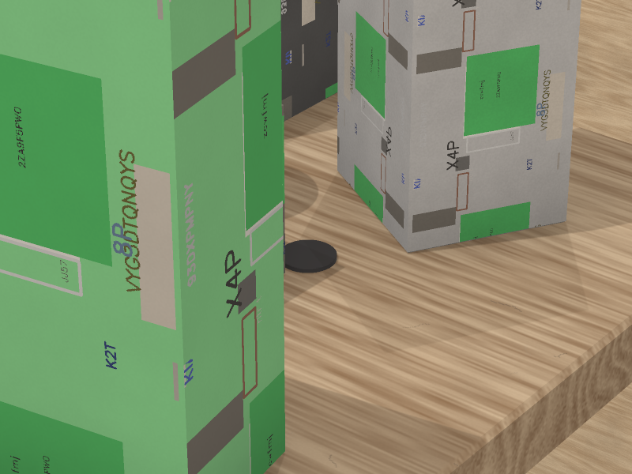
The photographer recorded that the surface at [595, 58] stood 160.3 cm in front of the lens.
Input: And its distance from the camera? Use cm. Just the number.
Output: 160.3
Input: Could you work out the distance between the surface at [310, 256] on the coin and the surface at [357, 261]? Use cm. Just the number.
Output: 2.2
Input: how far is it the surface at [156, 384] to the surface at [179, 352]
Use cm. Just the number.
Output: 2
